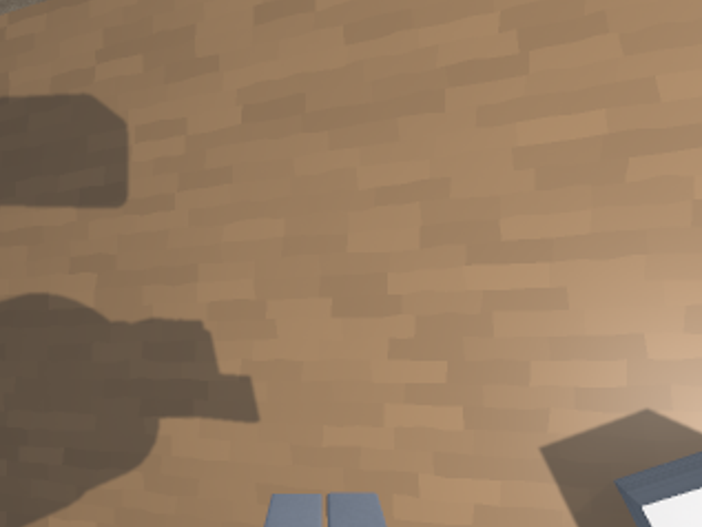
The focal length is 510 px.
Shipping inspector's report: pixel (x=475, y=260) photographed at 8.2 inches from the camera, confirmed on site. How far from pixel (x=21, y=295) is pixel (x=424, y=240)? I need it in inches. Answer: 8.6
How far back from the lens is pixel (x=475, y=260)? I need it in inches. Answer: 8.2
